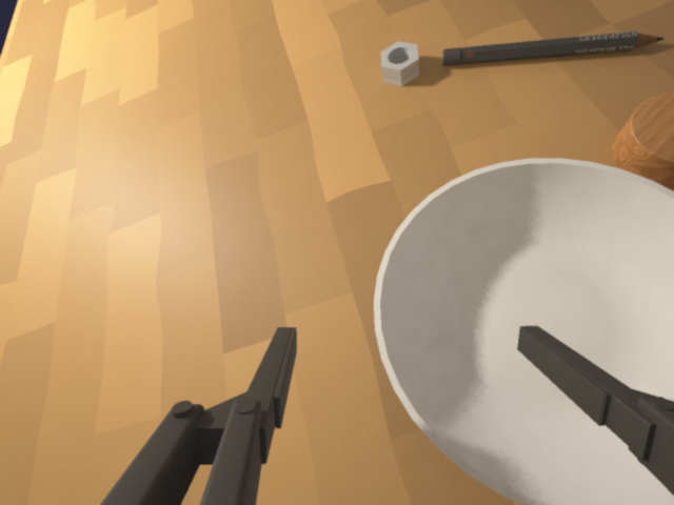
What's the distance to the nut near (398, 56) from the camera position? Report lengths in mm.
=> 252 mm
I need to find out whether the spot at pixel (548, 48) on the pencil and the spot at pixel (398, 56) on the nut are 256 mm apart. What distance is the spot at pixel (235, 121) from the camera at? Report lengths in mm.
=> 279 mm
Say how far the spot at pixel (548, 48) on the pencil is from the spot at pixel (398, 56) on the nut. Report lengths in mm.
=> 97 mm
